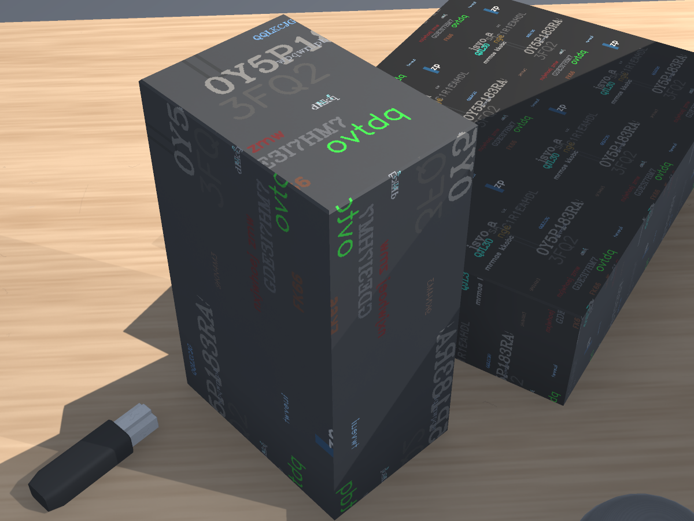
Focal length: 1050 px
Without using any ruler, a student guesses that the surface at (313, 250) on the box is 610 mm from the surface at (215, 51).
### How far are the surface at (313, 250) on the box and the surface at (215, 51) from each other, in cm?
9.3 centimetres

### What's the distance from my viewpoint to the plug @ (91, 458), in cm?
42.6 centimetres

